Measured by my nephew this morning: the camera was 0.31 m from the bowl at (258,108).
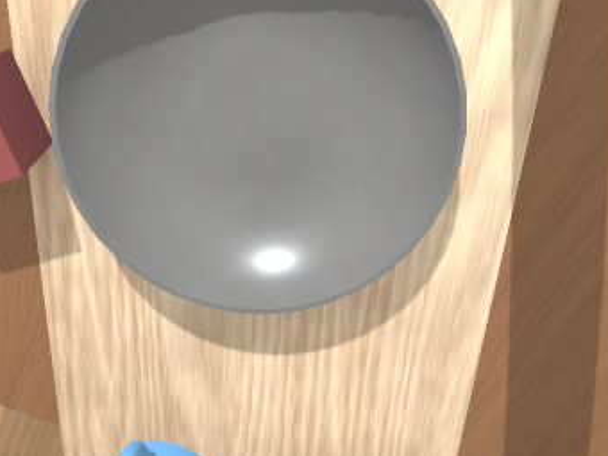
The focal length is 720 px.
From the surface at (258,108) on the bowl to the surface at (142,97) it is 0.05 m.
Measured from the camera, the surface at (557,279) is 0.35 m away.
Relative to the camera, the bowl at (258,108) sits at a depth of 0.31 m.
